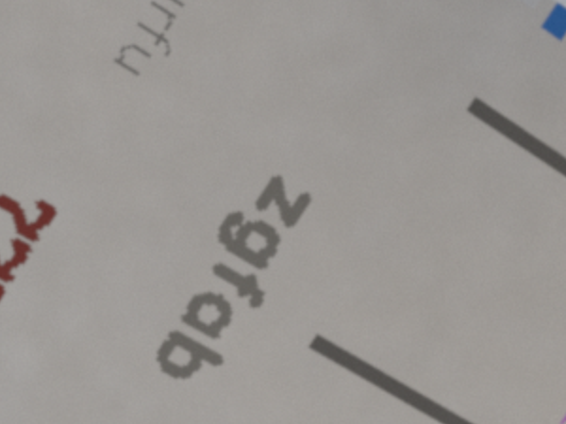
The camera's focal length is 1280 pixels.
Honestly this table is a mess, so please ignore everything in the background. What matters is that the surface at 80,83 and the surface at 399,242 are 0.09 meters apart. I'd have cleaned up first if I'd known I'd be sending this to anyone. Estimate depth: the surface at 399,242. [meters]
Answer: 0.327 meters
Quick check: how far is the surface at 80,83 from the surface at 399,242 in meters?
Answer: 0.09 meters
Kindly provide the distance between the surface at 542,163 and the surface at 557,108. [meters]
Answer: 0.015 meters
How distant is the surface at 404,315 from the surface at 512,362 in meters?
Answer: 0.034 meters
